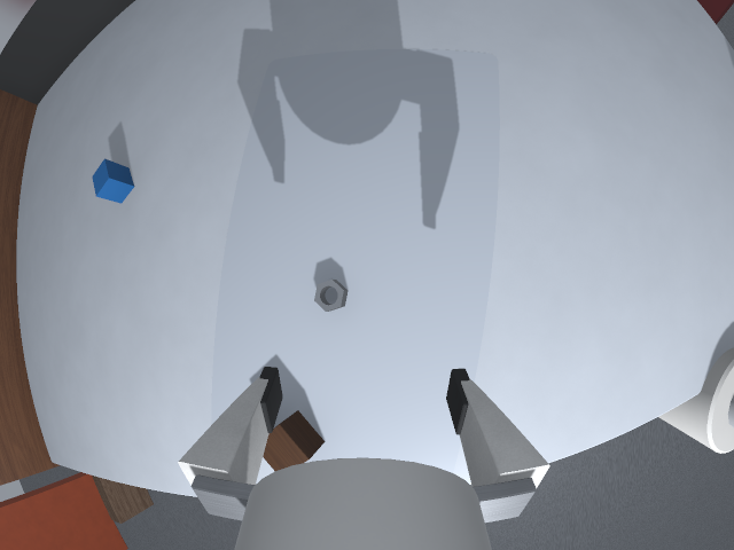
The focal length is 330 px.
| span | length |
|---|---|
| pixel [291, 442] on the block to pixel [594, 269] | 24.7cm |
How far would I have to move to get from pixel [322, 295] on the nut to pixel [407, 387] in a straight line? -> 9cm
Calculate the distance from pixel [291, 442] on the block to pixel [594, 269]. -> 24.7cm
